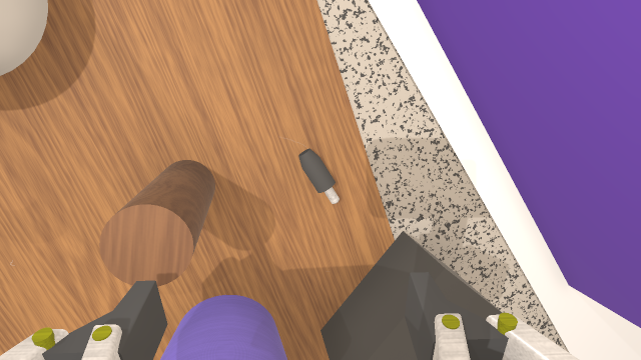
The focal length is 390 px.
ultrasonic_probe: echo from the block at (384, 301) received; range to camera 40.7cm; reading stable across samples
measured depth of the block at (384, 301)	40.7cm.
